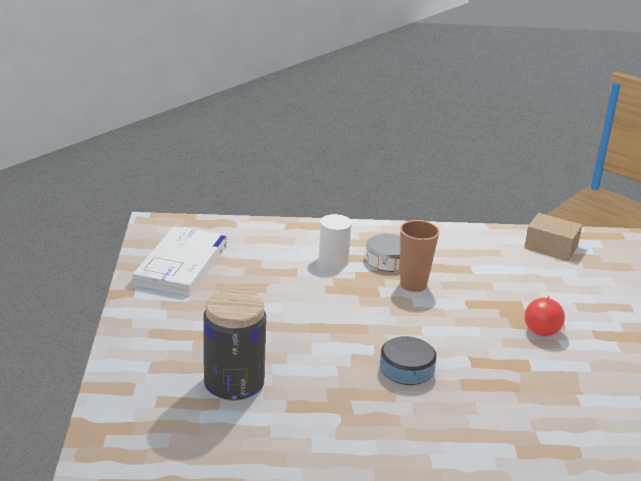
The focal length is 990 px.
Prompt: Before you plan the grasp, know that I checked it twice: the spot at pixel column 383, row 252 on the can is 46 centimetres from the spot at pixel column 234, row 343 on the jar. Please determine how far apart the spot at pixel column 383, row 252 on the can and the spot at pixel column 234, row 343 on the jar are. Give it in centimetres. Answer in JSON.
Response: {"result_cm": 46}

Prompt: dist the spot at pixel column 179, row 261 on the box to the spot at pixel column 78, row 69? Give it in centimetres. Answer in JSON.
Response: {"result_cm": 278}

